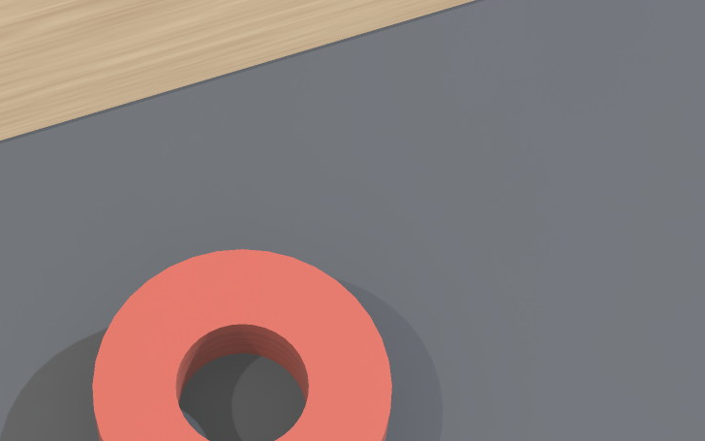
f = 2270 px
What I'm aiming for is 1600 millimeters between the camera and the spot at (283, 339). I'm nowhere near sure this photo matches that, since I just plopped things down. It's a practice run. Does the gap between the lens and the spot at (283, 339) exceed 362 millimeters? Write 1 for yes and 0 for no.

1

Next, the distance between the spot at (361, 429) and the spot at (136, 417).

54 millimeters

